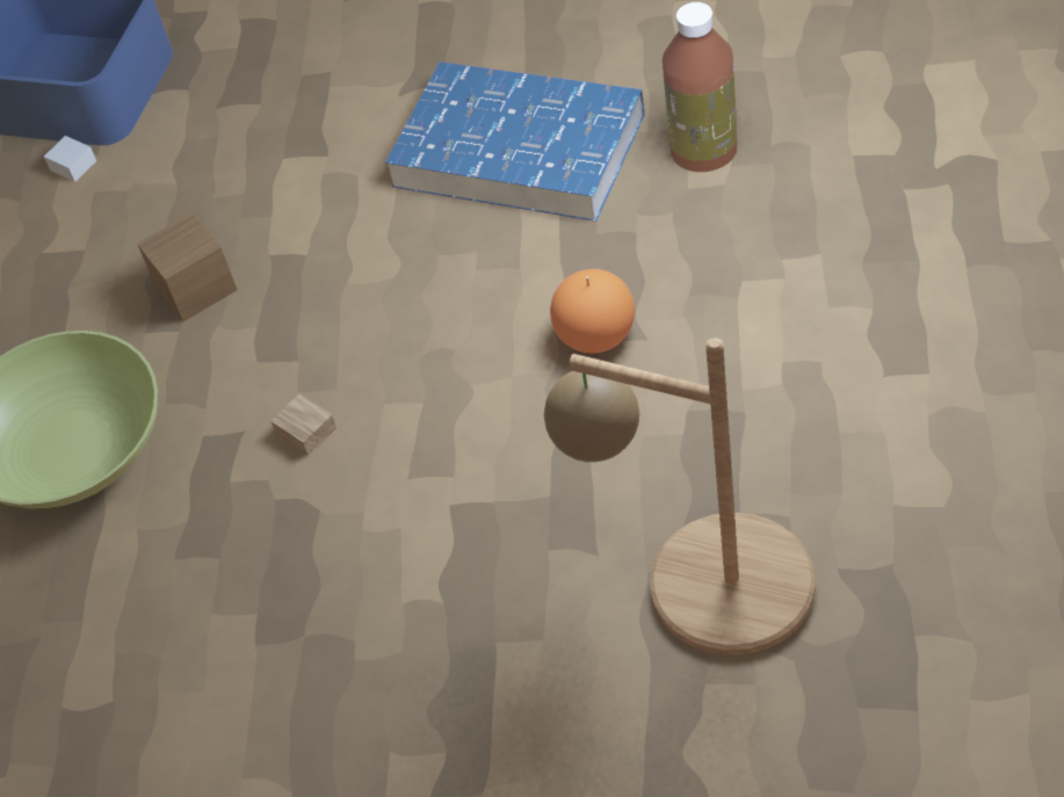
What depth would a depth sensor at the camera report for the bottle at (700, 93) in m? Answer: approx. 1.62 m
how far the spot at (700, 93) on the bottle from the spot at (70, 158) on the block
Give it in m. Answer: approx. 0.64 m
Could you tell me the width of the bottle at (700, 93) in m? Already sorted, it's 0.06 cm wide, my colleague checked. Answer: Roughly 0.06 m. The 0.06 cm figure must have the wrong number or unit.
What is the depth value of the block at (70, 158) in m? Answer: approx. 1.85 m
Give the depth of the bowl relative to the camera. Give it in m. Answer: approx. 1.67 m
